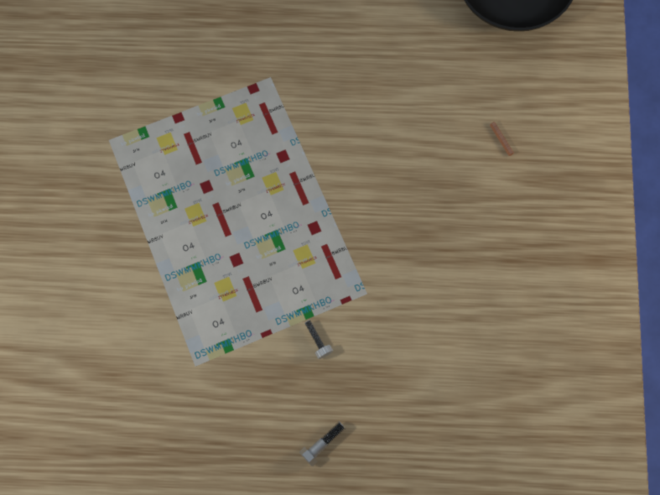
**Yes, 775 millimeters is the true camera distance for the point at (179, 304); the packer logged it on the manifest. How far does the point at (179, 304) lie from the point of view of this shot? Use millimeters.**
775

